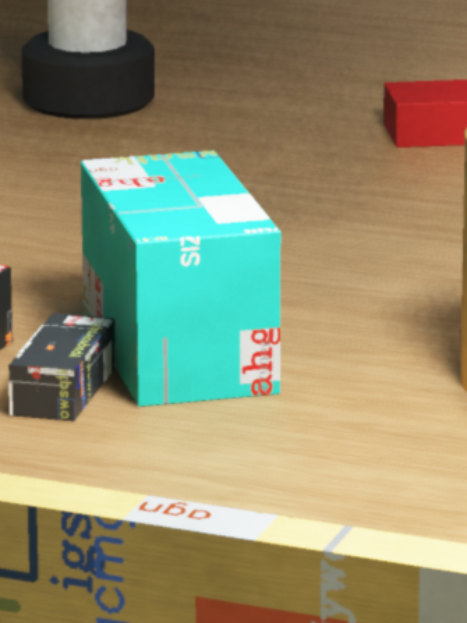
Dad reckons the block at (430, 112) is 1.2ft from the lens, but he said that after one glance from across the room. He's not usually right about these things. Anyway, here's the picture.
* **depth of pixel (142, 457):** 4.7ft
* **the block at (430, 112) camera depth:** 6ft
